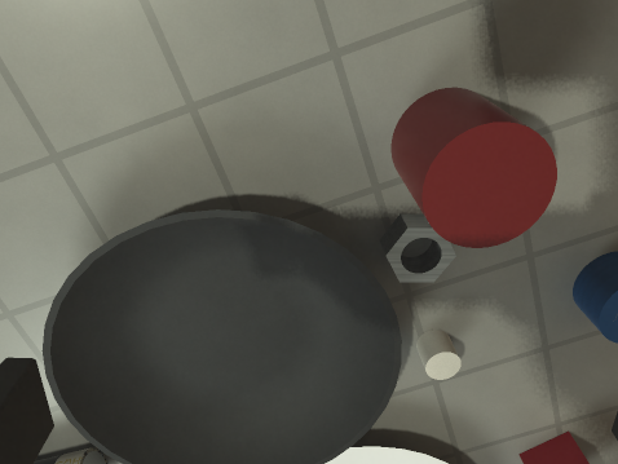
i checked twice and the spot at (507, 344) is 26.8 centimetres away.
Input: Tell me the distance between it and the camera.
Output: 26.8 centimetres.
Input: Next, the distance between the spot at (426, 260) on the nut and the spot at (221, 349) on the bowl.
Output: Around 10.1 centimetres.
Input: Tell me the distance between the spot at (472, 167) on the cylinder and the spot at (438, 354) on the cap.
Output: Around 10.6 centimetres.
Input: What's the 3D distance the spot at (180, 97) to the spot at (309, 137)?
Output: Around 5.1 centimetres.
